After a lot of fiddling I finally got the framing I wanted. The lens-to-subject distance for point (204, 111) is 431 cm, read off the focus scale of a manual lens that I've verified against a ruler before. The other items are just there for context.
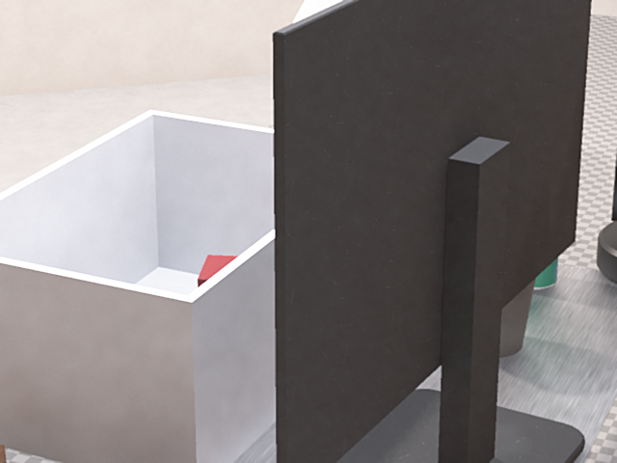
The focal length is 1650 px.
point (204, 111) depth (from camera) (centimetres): 431
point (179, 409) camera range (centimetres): 127
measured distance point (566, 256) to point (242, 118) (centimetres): 258
